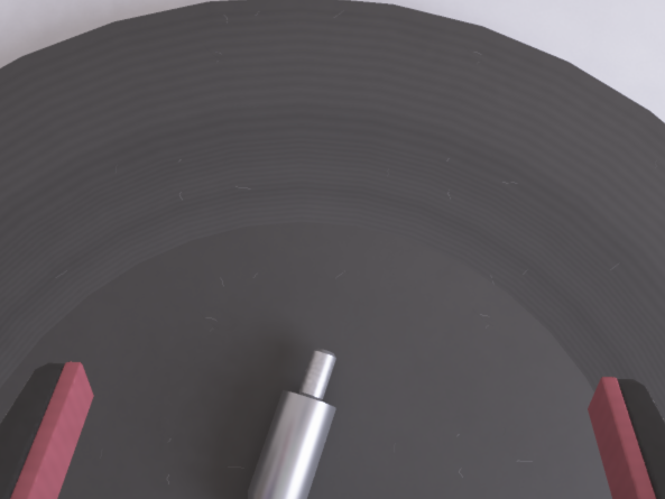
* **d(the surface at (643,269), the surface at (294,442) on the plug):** 89 mm
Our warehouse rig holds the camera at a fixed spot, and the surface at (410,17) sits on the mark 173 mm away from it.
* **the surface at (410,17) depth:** 173 mm
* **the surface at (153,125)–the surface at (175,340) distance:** 51 mm
